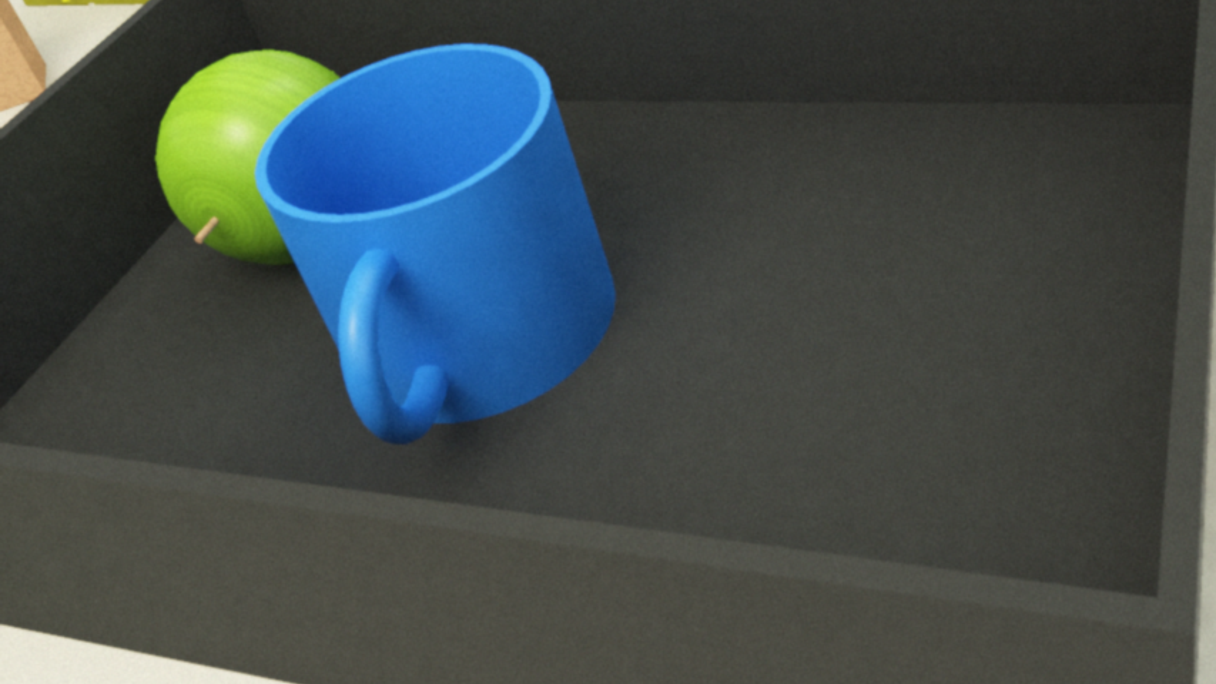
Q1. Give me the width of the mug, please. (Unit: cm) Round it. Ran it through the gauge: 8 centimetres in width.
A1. 8

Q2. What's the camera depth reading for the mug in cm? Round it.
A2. 35

